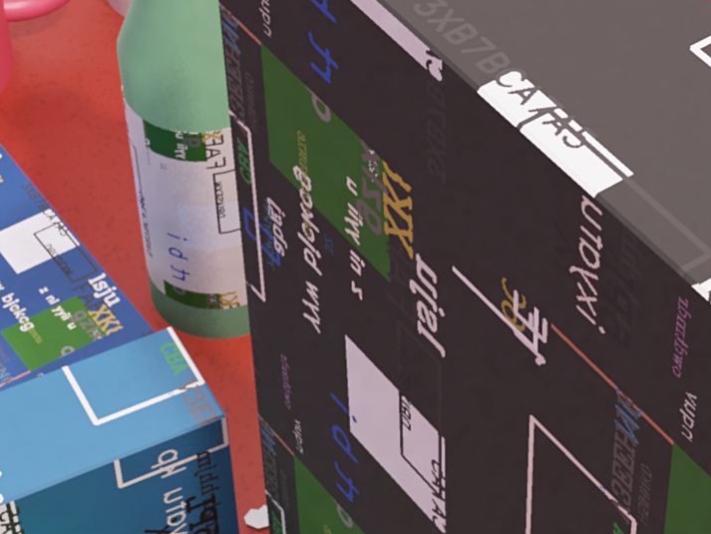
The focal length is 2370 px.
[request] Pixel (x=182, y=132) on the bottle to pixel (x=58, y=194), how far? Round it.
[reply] Approx. 13 cm
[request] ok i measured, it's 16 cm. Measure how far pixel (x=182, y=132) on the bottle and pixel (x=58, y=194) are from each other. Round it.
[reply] 16 cm
